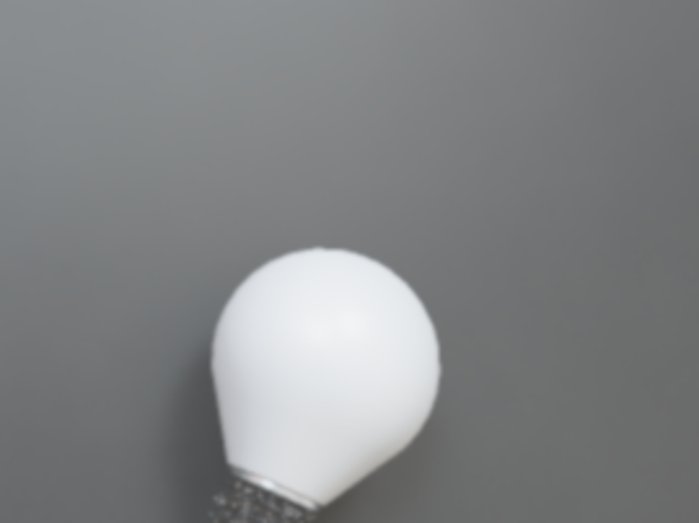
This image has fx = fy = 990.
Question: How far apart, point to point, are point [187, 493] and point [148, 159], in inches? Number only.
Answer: 2

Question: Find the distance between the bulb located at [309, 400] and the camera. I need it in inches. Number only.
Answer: 5

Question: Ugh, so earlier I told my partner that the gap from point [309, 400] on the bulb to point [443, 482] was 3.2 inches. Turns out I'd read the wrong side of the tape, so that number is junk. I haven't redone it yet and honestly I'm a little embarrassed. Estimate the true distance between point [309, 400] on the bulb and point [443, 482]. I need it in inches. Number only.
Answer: 1.7

